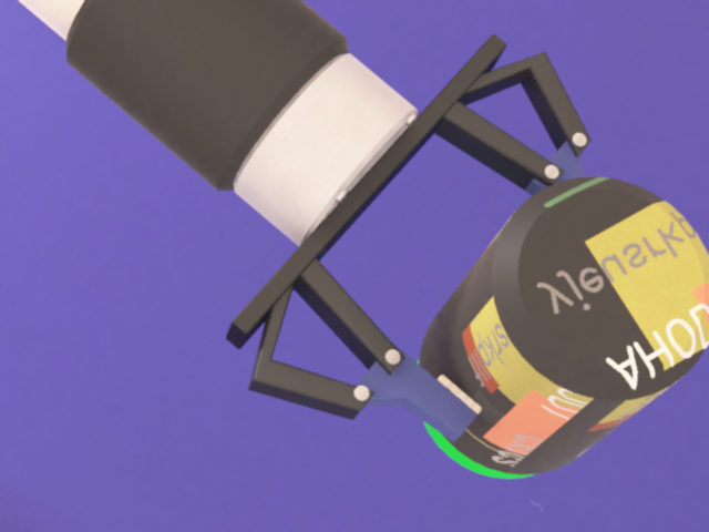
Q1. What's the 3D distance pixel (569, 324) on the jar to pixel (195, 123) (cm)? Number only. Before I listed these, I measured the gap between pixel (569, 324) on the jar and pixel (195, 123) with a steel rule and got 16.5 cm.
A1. 16.5

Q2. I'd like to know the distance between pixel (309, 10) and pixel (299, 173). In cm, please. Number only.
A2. 6.8

